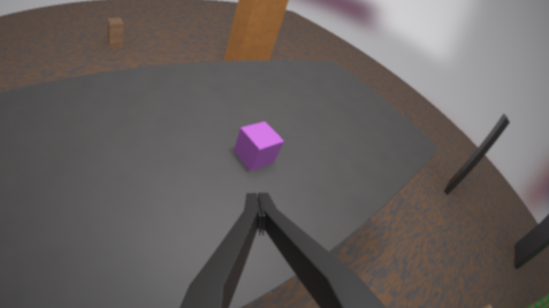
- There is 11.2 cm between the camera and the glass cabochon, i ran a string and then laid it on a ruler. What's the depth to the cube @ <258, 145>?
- ~38.8 cm
